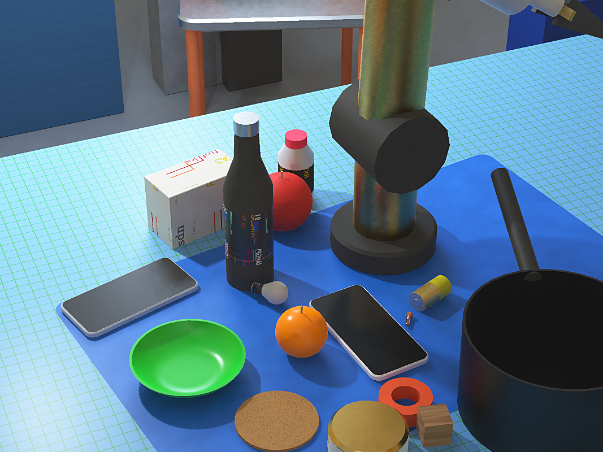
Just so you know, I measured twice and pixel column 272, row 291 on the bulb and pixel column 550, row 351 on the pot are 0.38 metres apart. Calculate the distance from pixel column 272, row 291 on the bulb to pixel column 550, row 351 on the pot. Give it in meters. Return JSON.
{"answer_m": 0.38}
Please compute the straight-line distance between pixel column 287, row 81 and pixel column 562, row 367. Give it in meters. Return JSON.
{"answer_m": 2.36}
